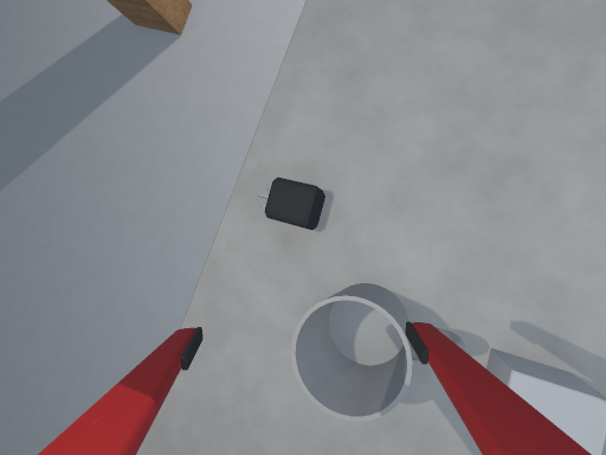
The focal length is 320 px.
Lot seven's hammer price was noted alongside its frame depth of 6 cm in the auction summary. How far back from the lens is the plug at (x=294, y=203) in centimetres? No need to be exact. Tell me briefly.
The plug at (x=294, y=203) is at a depth of 30 cm.
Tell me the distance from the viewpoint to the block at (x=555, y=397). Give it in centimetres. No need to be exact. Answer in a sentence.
Along the camera's viewing axis, the block at (x=555, y=397) is 21 cm out.
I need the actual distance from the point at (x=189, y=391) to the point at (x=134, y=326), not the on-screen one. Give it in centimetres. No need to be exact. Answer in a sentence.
The vector from the point at (x=189, y=391) to the point at (x=134, y=326) has a length of 121 cm.
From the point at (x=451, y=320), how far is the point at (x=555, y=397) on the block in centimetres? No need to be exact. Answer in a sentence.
The Euclidean distance from the point at (x=555, y=397) on the block to the point at (x=451, y=320) measures 9 cm.
